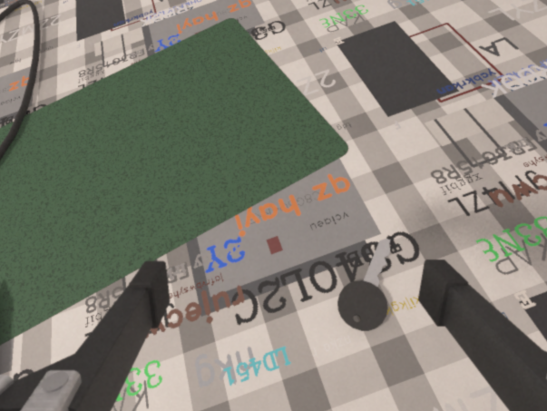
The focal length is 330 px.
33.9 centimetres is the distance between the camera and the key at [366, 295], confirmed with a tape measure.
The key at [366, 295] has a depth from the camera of 33.9 centimetres.
